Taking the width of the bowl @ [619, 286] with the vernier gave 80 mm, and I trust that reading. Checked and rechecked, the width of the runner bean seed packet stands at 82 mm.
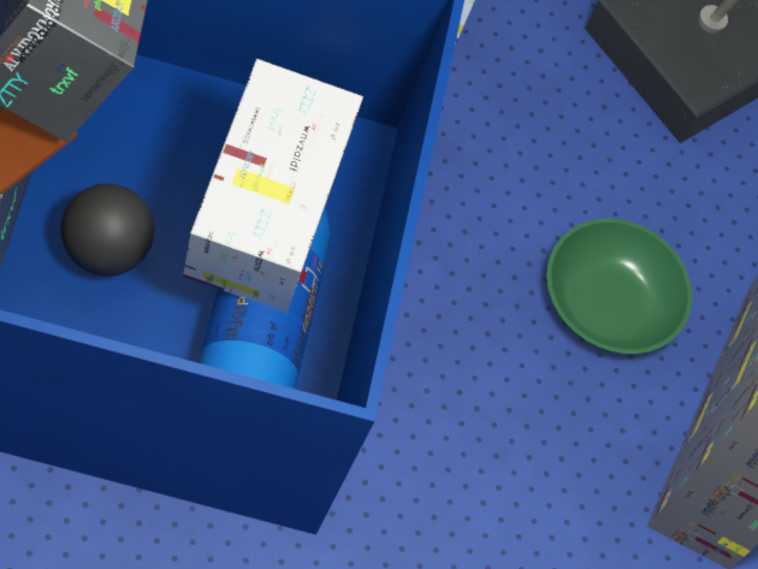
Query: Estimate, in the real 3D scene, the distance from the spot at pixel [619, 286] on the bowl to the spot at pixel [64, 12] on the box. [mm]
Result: 361 mm
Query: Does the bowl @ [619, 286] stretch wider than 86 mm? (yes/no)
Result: no
